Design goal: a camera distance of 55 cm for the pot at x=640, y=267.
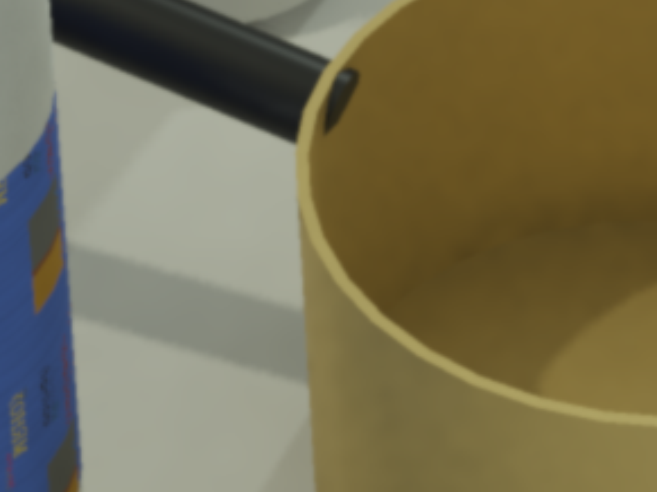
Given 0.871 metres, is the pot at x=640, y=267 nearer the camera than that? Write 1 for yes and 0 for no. 0
